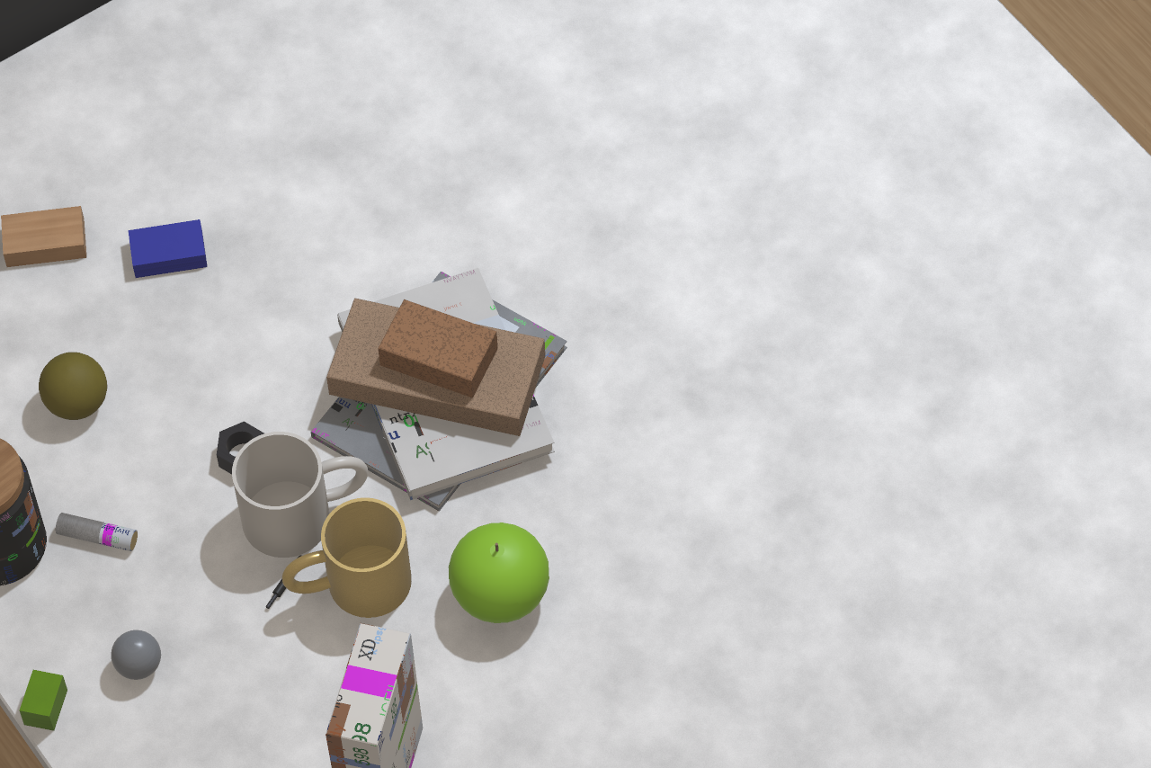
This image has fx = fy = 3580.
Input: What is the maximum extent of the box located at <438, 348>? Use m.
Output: 0.09
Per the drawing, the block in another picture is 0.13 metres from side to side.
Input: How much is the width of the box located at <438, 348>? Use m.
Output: 0.06
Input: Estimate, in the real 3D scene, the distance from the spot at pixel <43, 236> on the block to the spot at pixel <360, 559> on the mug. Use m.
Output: 0.42
